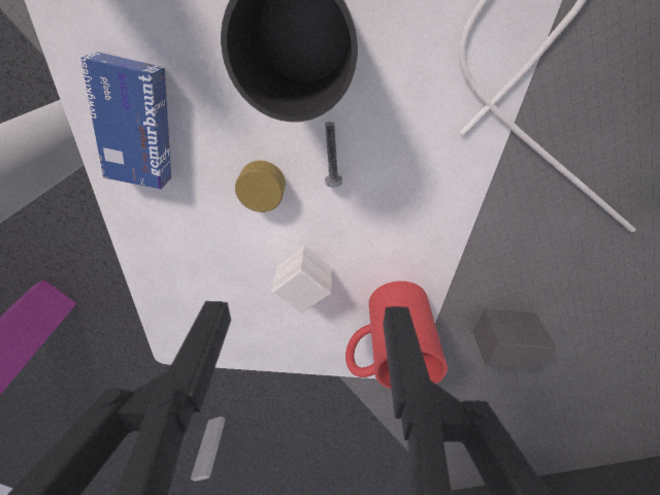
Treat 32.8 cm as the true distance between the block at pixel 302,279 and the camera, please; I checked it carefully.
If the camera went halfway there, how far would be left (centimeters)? 16.4 cm
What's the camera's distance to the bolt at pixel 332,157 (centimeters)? 28.6 cm
